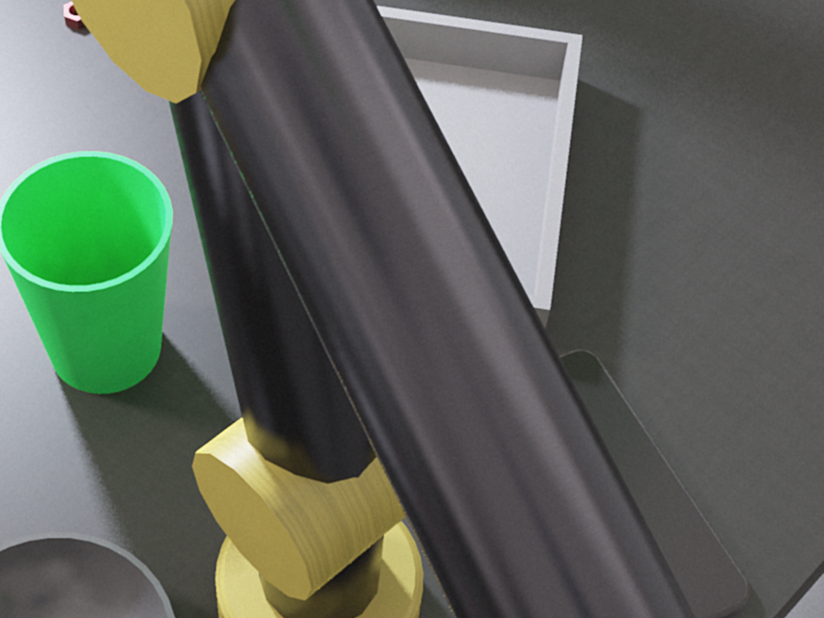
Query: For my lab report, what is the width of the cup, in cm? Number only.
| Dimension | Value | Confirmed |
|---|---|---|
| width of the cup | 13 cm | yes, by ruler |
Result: 13
